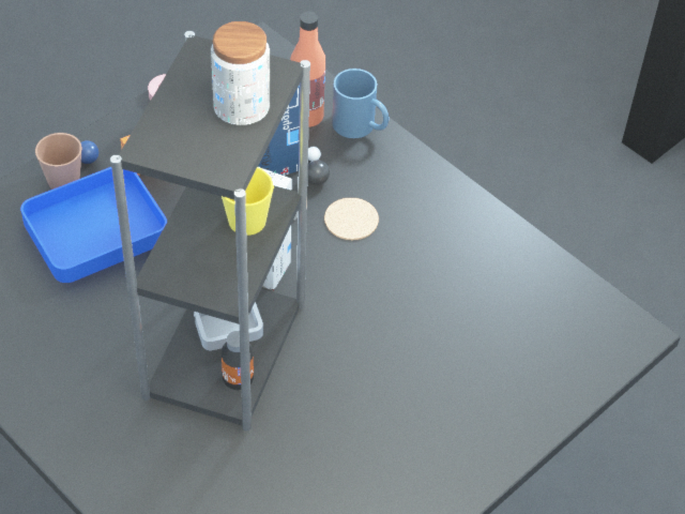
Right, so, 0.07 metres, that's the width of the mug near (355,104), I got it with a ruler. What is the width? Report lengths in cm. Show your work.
Actual size: about 7.0 cm (given)
Answer: 7.0 cm
